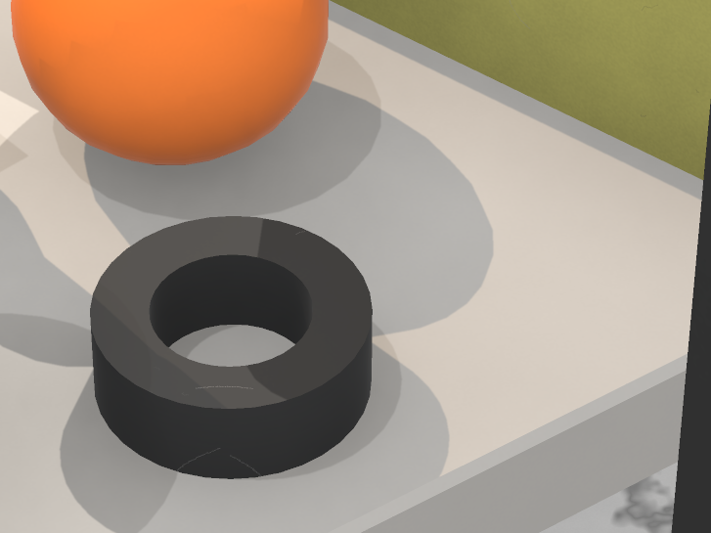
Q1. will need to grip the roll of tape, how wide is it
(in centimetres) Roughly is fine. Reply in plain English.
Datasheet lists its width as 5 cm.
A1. The width of the roll of tape is 5 cm.

